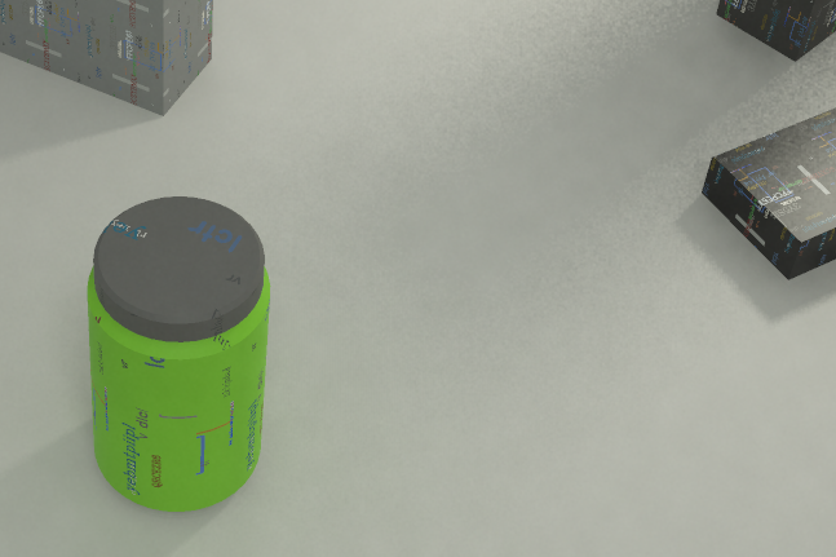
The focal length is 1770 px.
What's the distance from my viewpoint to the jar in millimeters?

694

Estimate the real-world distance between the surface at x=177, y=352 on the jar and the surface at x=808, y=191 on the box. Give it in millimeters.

370

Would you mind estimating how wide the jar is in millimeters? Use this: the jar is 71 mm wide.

71

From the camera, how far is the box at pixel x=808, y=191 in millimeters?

888

